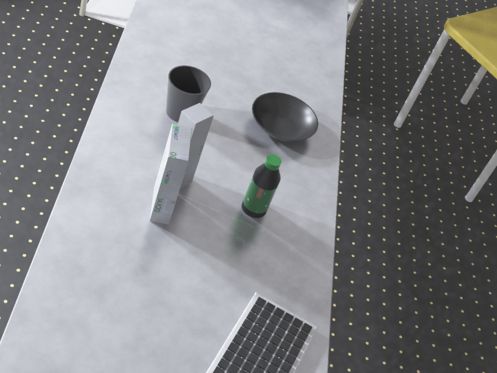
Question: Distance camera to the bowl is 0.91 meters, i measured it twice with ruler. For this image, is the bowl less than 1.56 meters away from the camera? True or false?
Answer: True

